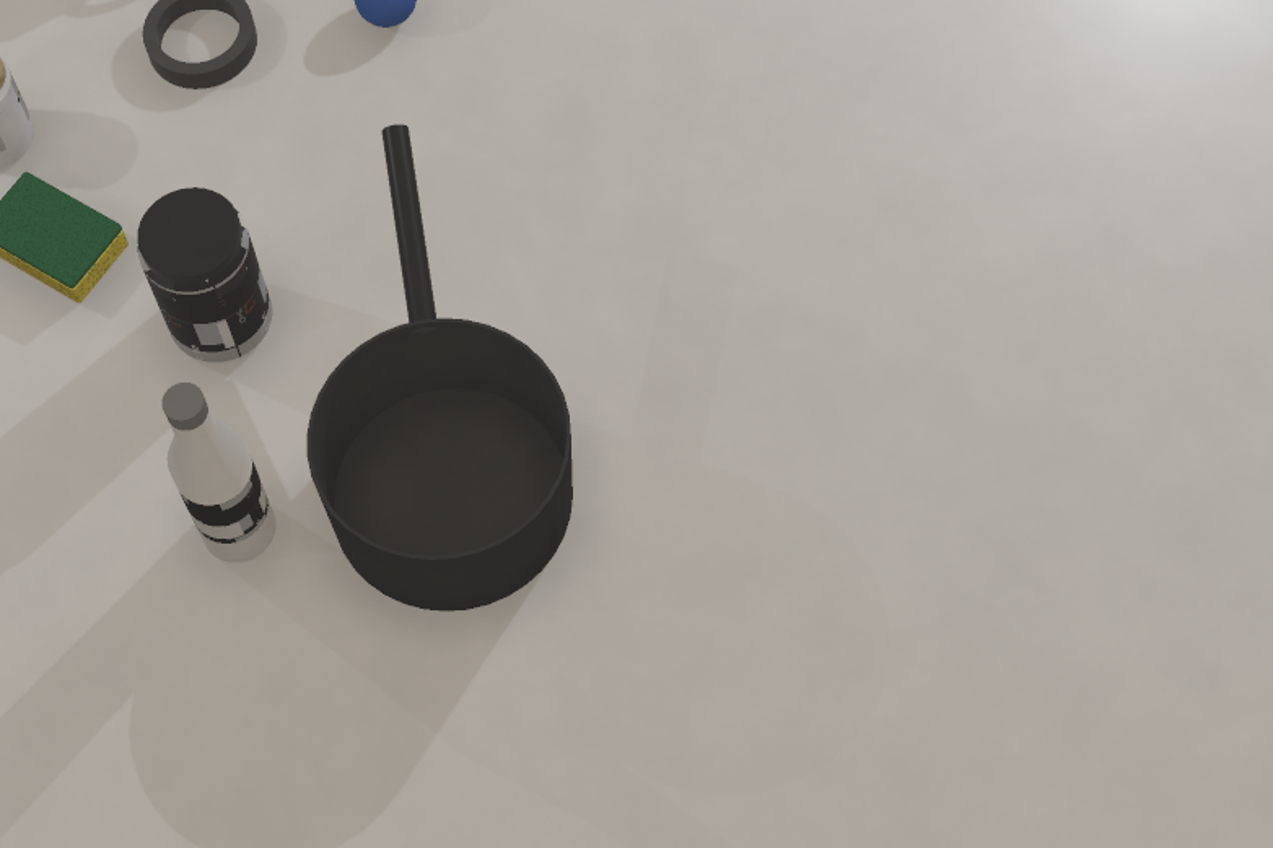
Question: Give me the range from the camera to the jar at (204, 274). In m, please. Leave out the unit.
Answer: 1.69

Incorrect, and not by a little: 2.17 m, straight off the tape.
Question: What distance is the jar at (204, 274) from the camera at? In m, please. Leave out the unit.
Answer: 2.17

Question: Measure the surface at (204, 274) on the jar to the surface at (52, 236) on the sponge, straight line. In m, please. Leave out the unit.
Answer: 0.28

